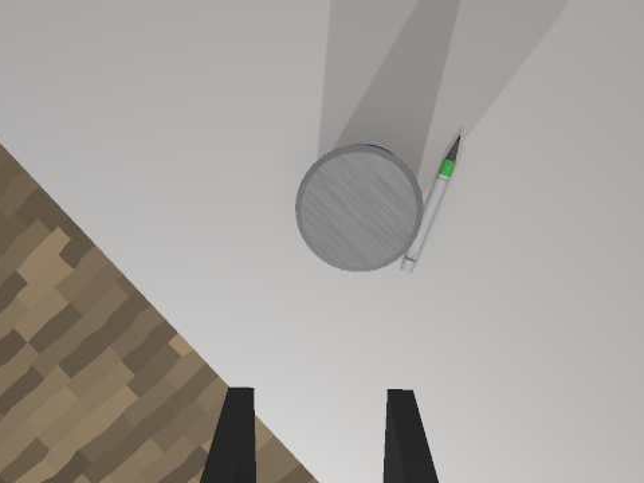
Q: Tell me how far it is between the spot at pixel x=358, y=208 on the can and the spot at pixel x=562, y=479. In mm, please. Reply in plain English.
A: It's about 300 mm.
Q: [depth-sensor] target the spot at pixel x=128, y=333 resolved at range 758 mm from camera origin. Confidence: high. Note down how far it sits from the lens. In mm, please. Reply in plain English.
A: The camera is 758 mm from the spot at pixel x=128, y=333.
